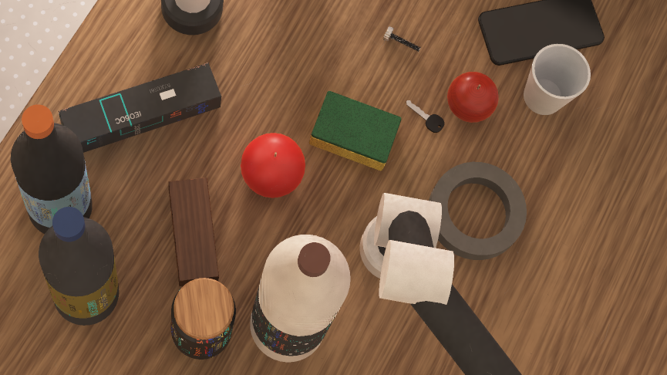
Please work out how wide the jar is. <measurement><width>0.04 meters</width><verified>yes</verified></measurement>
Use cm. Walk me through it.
True span ≈ 4.0 cm (as stated)
Answer: 4.0 cm
